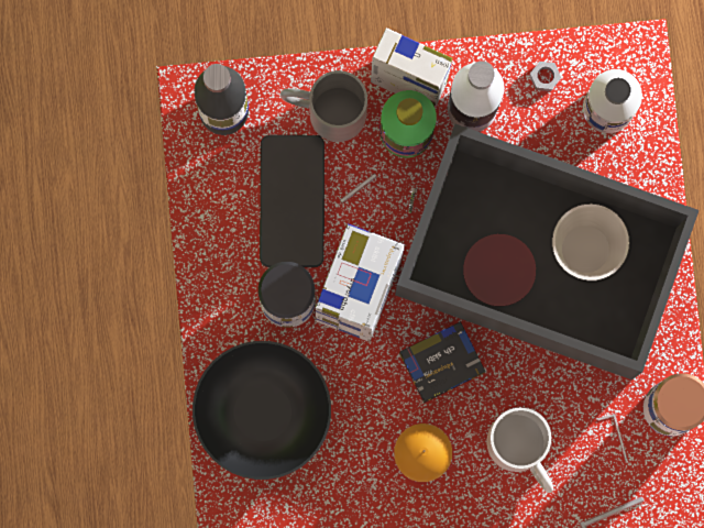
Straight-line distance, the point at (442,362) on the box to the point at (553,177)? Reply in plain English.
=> Looks like 0.25 metres.
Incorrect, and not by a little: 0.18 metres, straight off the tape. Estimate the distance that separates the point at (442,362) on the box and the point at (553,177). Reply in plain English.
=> I'll go with the given 0.18 metres.
